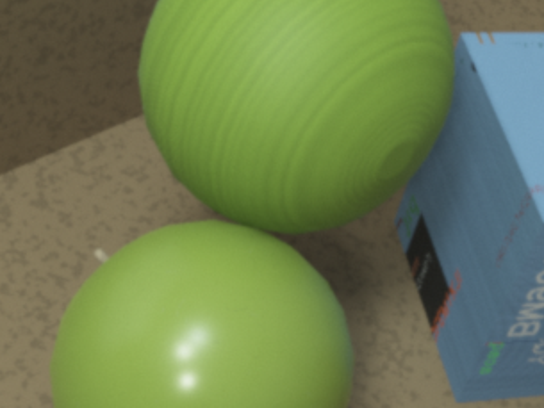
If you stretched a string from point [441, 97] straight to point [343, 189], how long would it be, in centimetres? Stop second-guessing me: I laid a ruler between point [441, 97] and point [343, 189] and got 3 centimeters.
According to the information above, 3 centimeters.
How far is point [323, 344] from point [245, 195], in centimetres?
It comes to 4 centimeters.
